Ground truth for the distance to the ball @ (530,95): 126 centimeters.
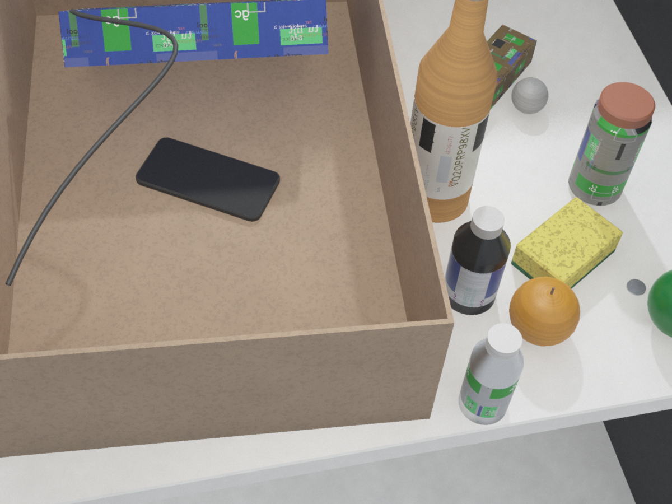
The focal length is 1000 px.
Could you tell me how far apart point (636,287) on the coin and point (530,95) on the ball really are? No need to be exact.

approximately 29 centimeters

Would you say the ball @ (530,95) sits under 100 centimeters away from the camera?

no

